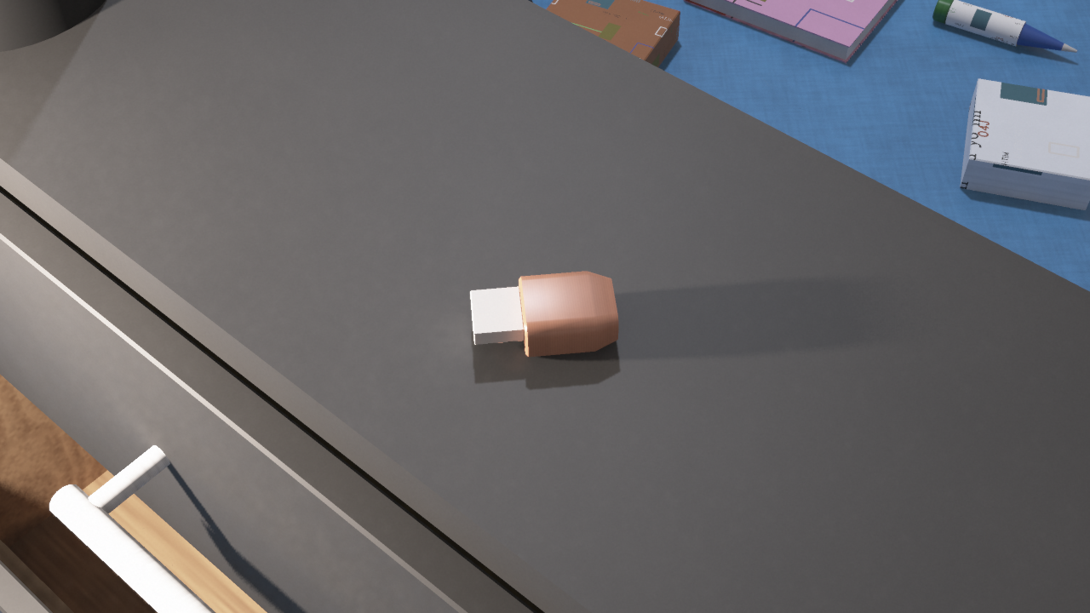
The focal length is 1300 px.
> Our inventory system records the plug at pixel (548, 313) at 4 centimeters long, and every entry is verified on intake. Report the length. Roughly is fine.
4 centimeters
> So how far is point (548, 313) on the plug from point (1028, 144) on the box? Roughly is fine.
approx. 65 centimeters
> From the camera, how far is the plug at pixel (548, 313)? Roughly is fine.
approx. 36 centimeters
